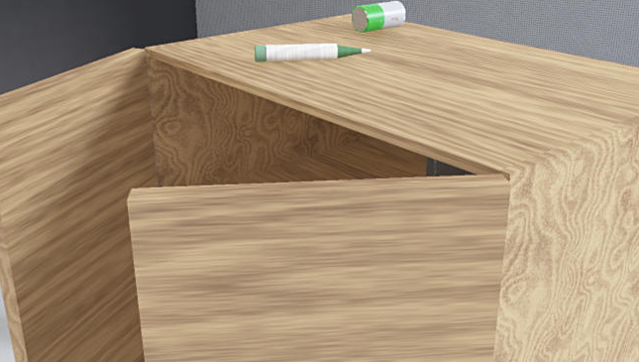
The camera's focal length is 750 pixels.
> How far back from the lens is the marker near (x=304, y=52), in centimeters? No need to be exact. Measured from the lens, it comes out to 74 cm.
74 cm
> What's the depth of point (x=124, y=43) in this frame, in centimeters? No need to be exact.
457 cm
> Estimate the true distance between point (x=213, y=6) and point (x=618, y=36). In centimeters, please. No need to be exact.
257 cm
